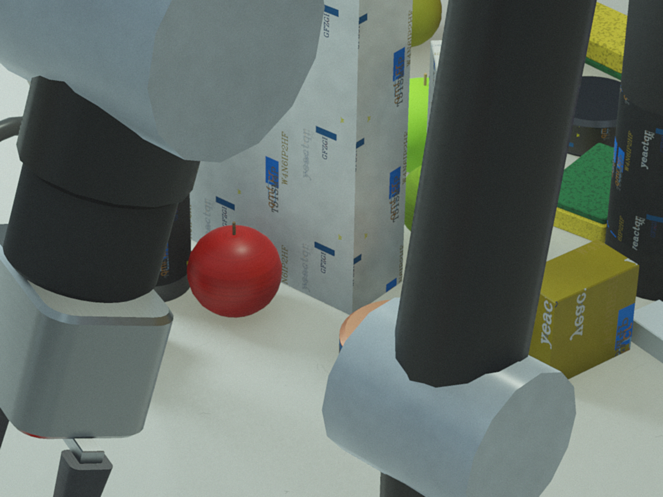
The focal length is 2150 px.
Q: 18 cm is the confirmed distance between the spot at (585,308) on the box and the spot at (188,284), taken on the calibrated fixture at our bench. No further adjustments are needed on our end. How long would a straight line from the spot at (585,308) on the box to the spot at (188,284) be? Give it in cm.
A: 18 cm
